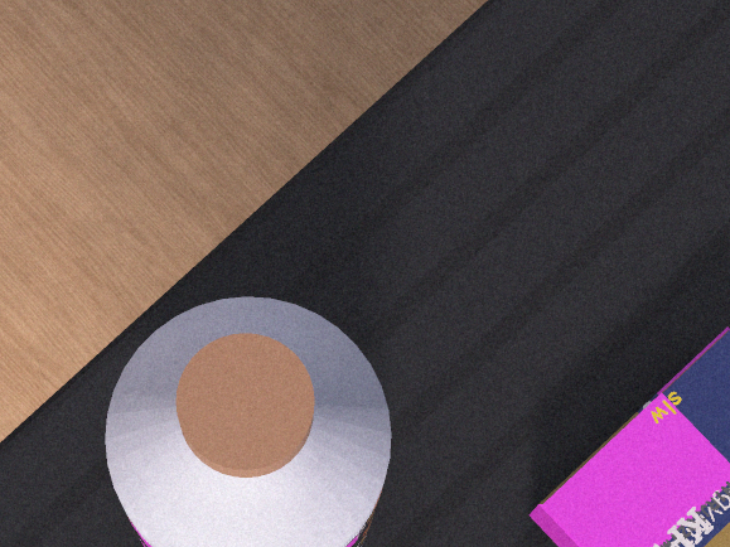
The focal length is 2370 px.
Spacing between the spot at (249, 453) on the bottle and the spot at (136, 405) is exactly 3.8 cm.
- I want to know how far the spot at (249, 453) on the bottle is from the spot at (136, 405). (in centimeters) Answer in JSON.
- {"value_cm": 3.8}
